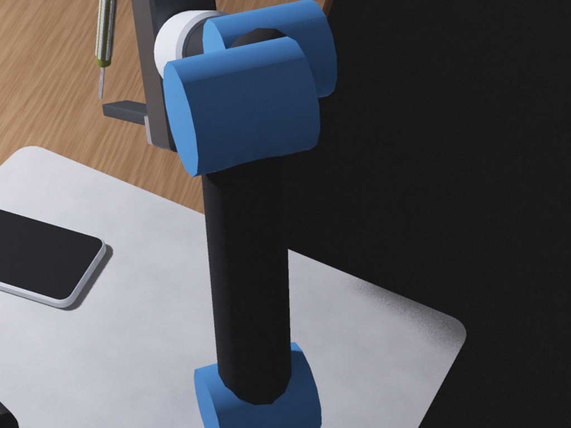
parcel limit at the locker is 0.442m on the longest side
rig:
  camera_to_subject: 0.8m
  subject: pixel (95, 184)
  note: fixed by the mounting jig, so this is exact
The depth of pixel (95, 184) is 0.8m.
